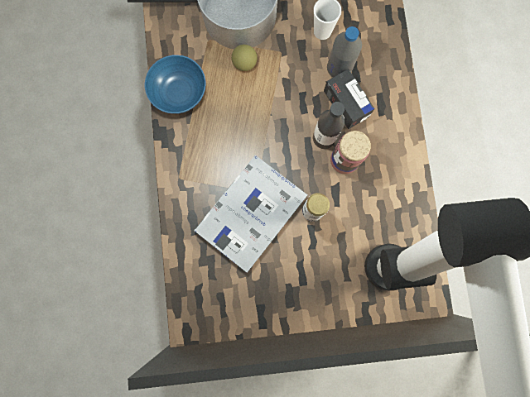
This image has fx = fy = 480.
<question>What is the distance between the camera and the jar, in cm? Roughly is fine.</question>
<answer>About 107 cm</answer>
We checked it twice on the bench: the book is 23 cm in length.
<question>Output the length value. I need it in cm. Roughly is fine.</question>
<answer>23 cm</answer>
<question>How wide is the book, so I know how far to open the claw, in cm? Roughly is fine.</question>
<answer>About 16 cm</answer>
